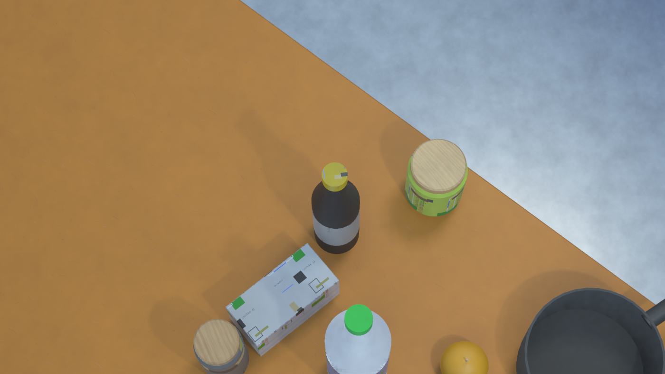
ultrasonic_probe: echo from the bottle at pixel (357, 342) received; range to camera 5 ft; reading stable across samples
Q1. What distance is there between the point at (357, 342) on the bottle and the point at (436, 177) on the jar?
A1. ~1.2 ft

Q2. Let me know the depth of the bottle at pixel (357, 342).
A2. 5 ft

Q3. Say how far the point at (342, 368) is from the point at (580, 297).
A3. ~1.3 ft

